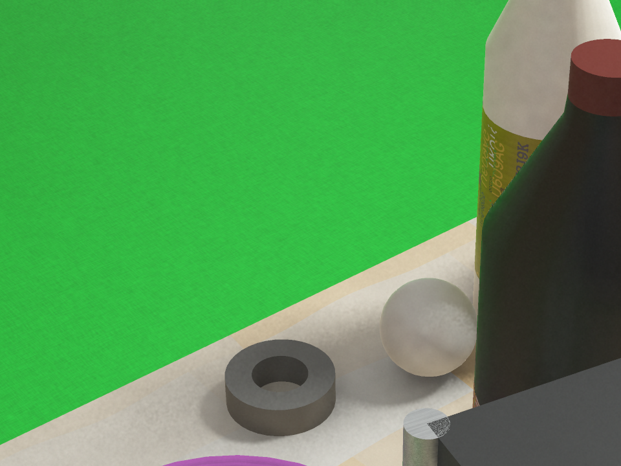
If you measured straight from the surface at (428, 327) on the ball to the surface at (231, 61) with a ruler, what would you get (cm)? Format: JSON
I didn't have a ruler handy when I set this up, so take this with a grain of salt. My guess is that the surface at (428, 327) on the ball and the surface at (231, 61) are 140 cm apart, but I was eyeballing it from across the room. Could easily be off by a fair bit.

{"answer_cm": 217.9}

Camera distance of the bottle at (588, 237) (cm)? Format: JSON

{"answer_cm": 57.6}

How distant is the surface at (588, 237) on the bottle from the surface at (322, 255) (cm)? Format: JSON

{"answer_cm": 189.3}

